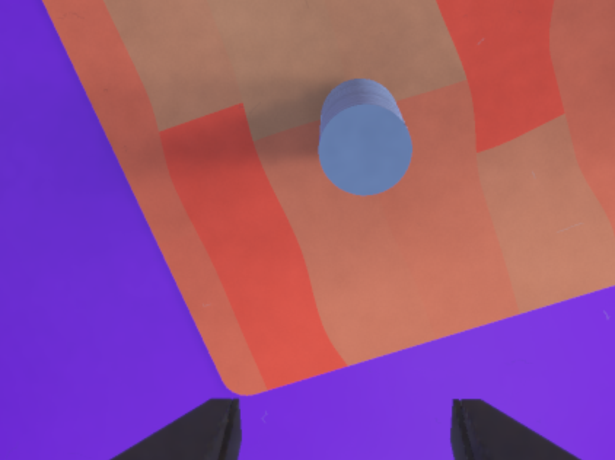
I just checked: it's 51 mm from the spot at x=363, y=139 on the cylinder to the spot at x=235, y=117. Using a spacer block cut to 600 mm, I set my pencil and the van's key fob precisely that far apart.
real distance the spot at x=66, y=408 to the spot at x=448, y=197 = 142 mm
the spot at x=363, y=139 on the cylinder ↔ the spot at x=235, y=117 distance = 51 mm
